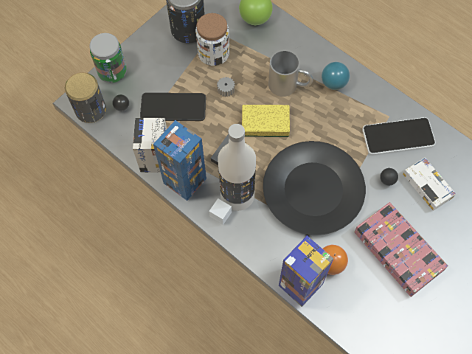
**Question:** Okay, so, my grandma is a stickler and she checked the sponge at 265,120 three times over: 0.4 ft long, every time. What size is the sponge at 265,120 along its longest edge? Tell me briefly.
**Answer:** 0.4 ft.

